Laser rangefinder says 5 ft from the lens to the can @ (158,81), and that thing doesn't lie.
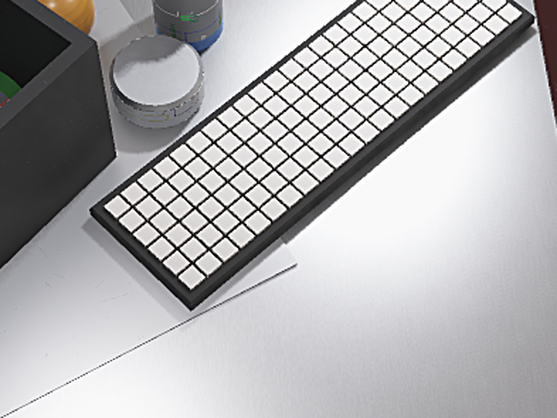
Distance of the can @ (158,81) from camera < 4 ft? no
